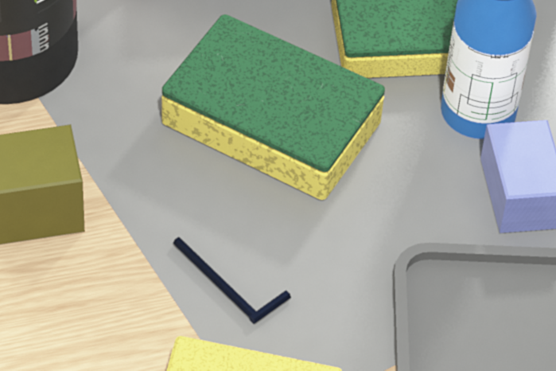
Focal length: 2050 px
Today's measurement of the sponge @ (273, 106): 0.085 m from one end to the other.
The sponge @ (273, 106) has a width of 0.057 m.
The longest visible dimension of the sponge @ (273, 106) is 0.085 m.
